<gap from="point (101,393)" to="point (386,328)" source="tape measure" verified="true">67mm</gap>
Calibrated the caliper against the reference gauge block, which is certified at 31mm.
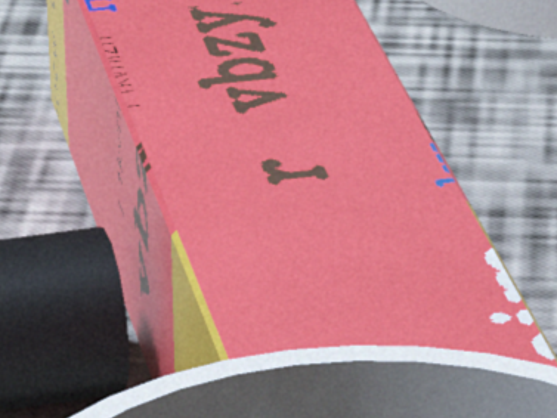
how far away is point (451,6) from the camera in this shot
685mm
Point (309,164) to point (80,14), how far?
72mm
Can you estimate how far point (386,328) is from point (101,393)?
67mm
